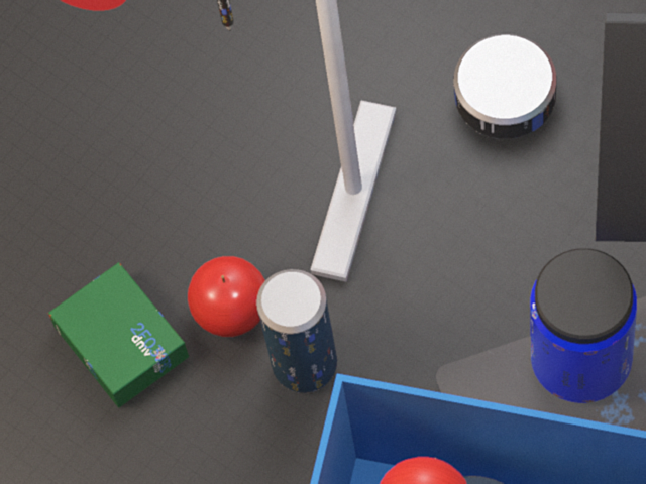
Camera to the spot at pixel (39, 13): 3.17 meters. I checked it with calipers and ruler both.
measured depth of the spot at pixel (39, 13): 3.17 meters
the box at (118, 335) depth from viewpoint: 2.94 meters
